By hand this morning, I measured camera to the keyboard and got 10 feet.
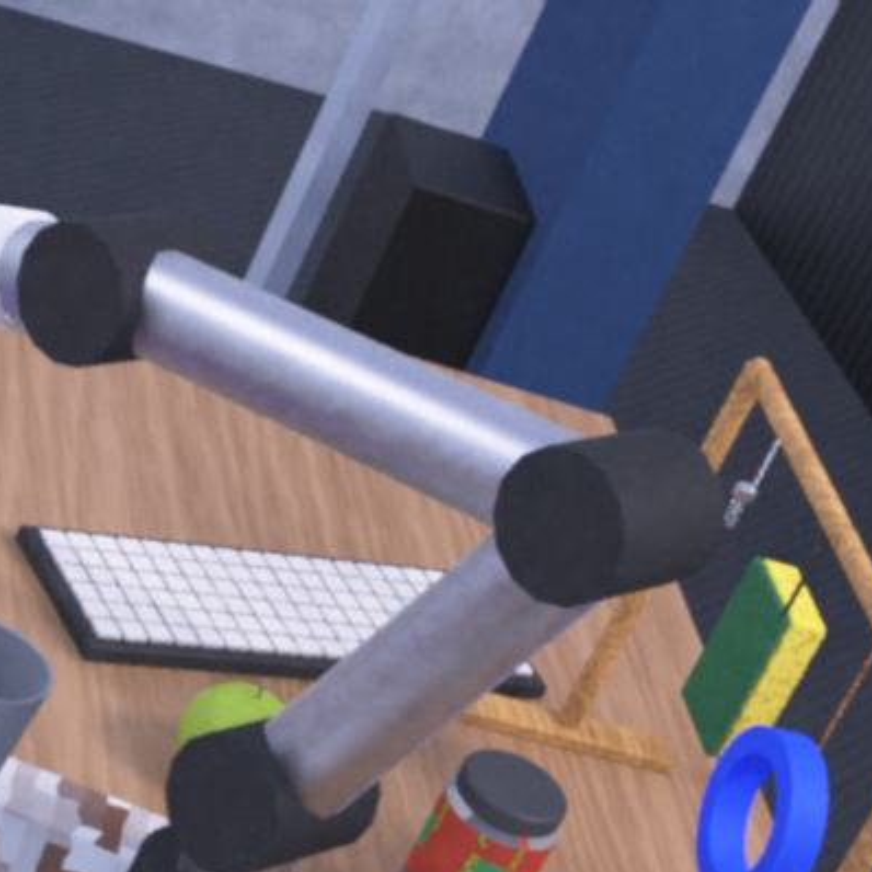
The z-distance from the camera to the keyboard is 10 feet.
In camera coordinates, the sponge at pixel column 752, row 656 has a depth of 9 feet.
